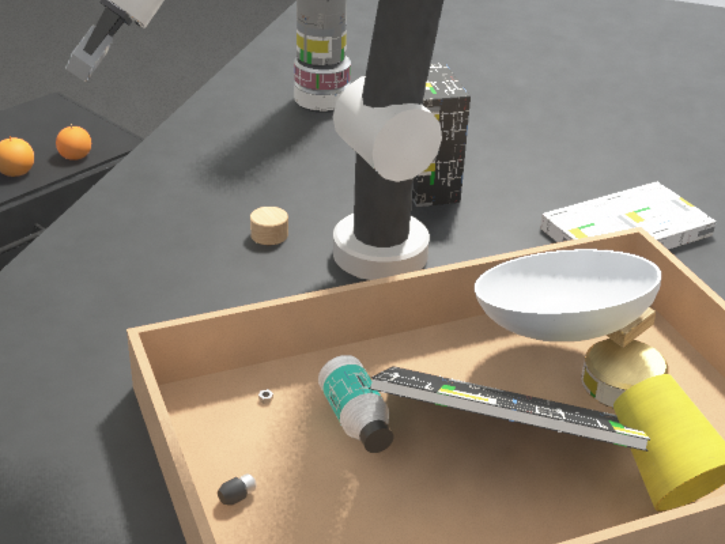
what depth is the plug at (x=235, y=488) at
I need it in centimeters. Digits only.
99.1
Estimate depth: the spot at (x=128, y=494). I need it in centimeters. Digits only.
101.2
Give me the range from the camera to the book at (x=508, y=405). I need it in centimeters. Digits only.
97.3
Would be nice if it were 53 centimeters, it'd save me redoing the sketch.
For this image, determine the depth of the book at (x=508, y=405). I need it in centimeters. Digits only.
97.3
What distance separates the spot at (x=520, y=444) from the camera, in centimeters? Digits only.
108
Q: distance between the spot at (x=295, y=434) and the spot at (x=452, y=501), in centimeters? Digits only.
17
